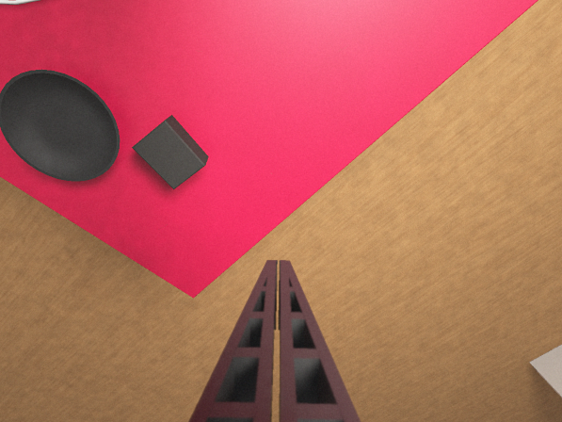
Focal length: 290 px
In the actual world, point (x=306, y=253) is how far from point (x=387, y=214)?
Roughly 452 mm.

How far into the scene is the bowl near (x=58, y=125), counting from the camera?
Roughly 301 mm.

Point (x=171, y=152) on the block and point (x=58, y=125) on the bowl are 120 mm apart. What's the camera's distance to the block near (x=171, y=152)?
Roughly 290 mm.

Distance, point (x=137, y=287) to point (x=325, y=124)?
Roughly 1450 mm.

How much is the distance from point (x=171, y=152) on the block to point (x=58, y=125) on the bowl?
120 mm.

